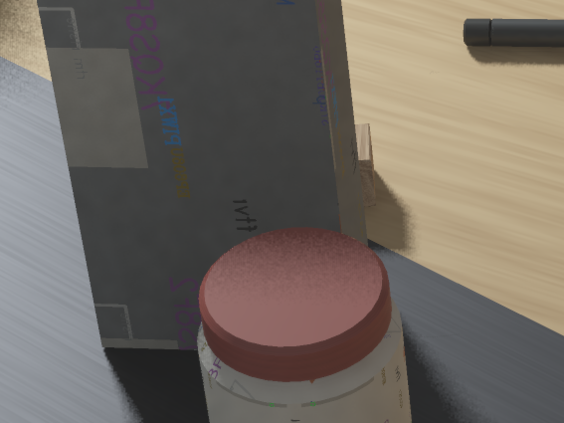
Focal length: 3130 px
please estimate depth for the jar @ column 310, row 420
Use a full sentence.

The depth of the jar @ column 310, row 420 is 0.975 m.

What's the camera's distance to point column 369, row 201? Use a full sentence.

The camera depth at point column 369, row 201 is 1.197 m.

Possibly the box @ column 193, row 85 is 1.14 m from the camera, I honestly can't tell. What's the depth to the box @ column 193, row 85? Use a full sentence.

In camera coordinates, the box @ column 193, row 85 has a depth of 1.063 m.

